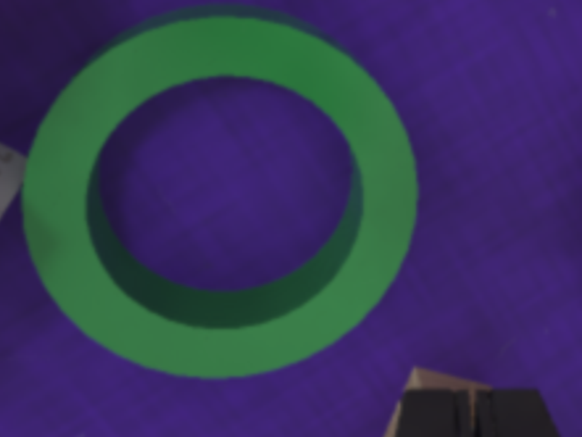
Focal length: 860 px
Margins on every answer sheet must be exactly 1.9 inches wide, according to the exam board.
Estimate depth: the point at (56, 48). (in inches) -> The camera is 9.9 inches from the point at (56, 48).
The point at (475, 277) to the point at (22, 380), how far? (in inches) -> Roughly 5.8 inches.
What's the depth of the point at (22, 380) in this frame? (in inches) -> Around 11.4 inches.
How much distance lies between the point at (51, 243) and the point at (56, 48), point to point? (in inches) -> About 2.1 inches apart.
